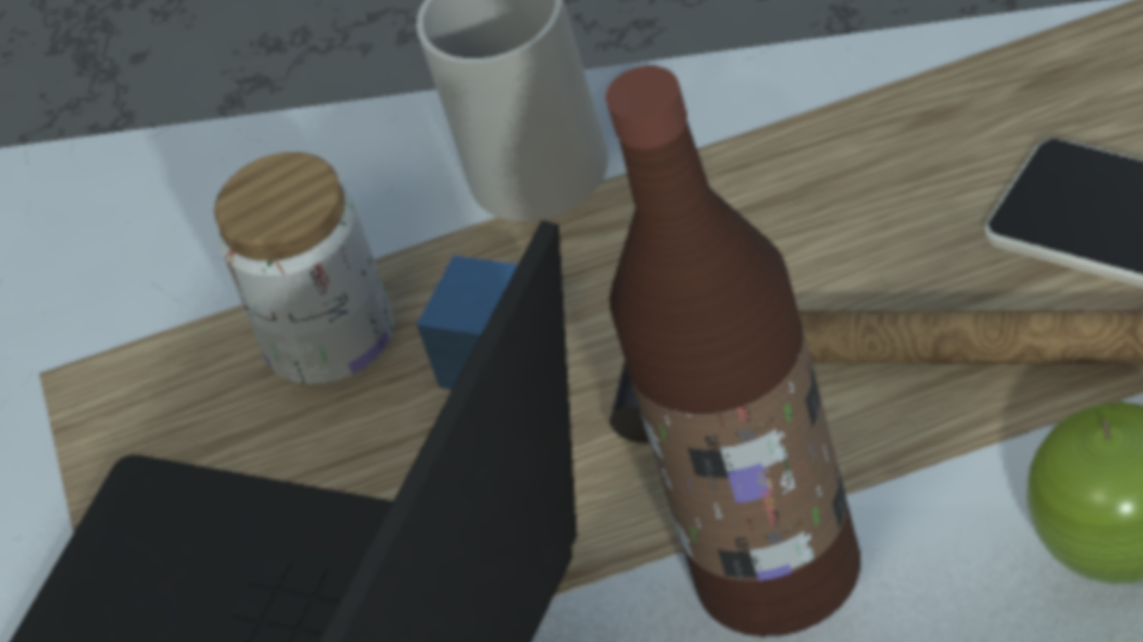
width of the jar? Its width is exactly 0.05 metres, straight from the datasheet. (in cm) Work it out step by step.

Physical size = 5.0 cm (as stated)
So the width is 5.0 cm.
